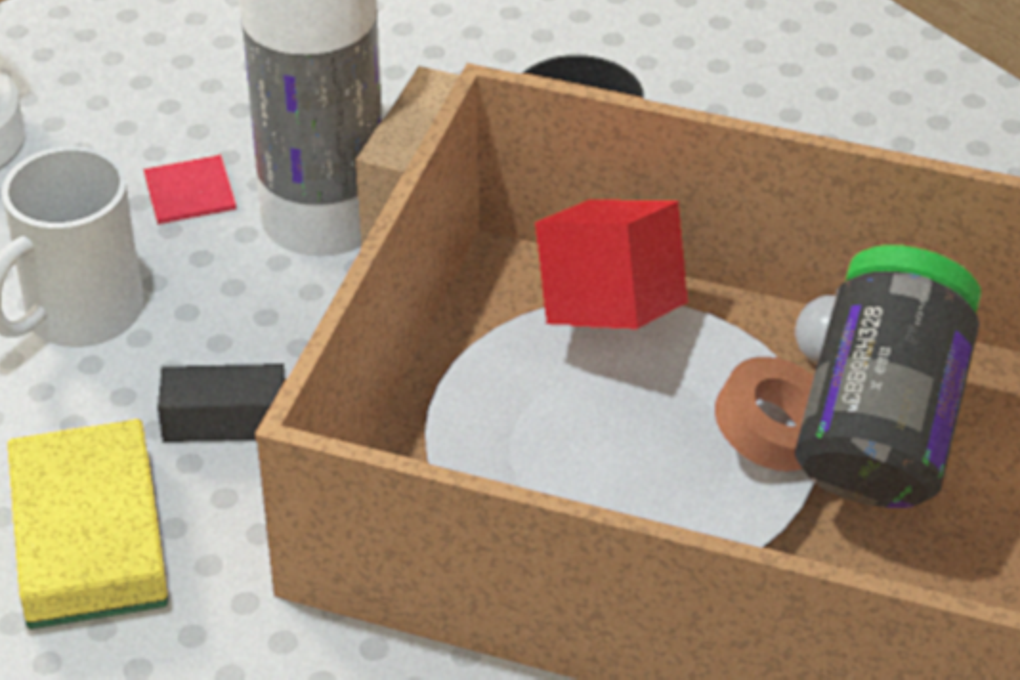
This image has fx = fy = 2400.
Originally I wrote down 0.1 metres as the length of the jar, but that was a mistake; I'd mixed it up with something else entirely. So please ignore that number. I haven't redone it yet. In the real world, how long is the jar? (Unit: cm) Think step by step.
Depth: about 120.9 cm
Opposite edges: (860, 500), (922, 250)
Span in pixels = sqrt((922 - 860)^2 + (500 - 250)^2) = 258 px
True span = depth * span in pixels / focal length = 120.9 * 258 / 2400 = 13.0 cm
